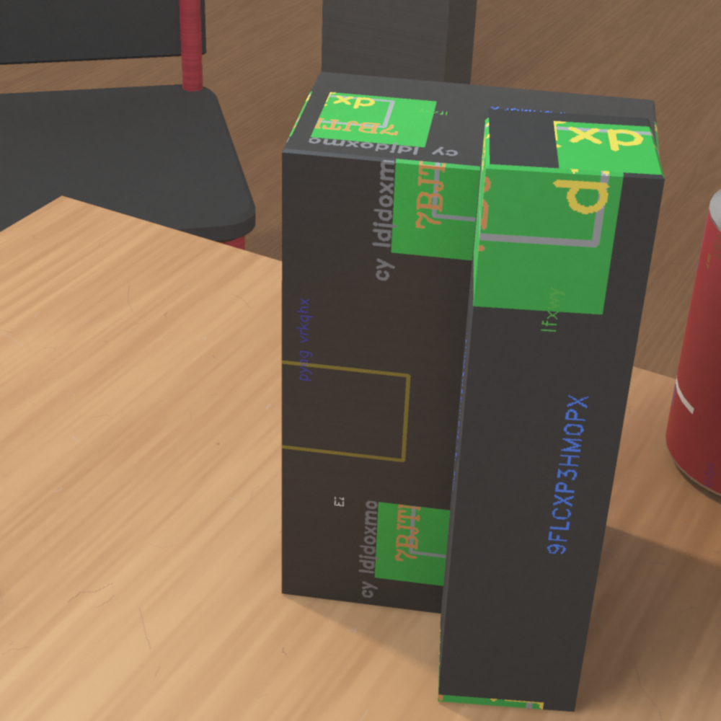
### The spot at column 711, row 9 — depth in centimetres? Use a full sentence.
The camera is separated from the spot at column 711, row 9 by 364.5 centimeters.

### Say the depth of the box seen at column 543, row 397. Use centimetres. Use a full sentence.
The z-distance from the camera to the box seen at column 543, row 397 is 36.1 centimeters.

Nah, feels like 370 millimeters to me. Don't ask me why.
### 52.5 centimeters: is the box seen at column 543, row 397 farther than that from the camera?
no

